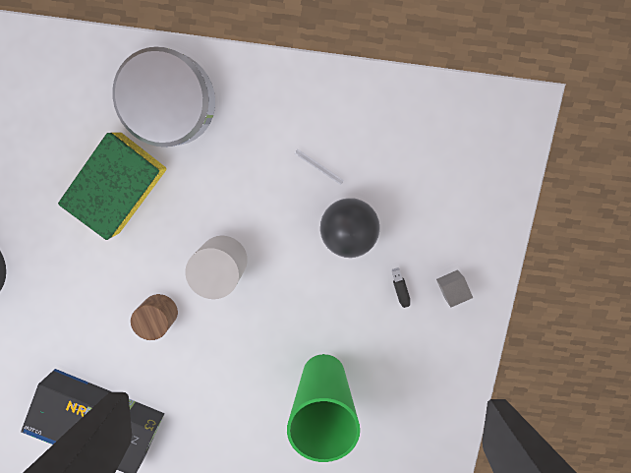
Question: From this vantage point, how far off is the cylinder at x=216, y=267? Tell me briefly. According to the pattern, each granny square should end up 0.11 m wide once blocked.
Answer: Its depth is about 0.43 m.

